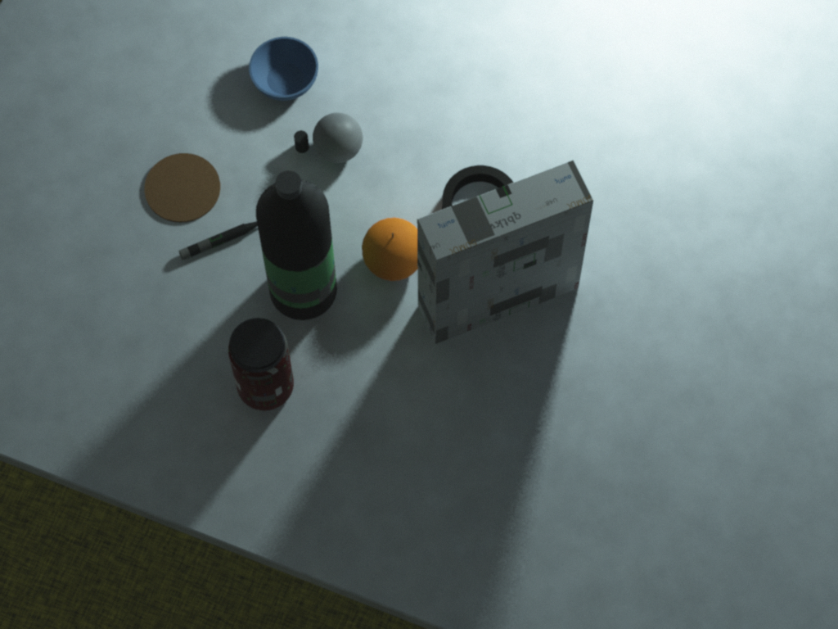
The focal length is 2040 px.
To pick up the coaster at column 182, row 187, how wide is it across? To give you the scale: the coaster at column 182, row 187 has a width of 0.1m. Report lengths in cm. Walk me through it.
True span = 10.0 cm (from the question)
So the width is 10.0 cm.
